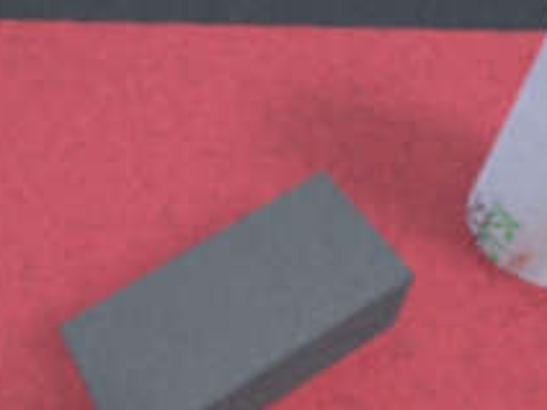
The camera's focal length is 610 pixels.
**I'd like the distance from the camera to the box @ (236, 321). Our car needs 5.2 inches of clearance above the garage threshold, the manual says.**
7.1 inches

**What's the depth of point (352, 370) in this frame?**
8.6 inches

